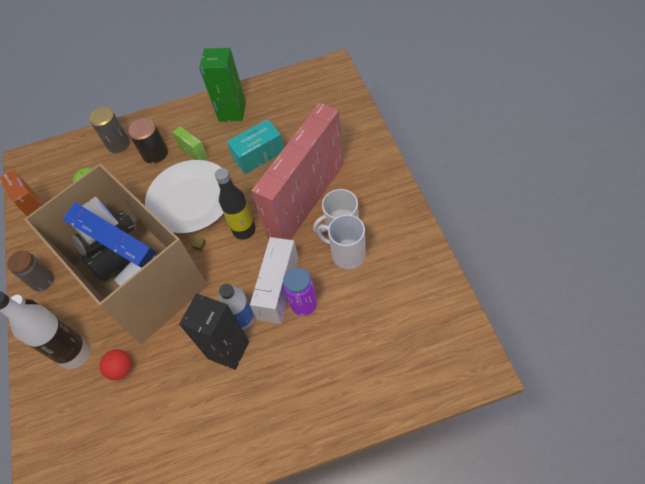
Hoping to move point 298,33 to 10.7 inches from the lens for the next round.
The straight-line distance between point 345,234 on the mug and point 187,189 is 17.9 inches.
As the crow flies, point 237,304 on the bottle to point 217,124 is 25.2 inches.
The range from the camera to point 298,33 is 107.7 inches.
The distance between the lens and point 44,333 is 43.4 inches.
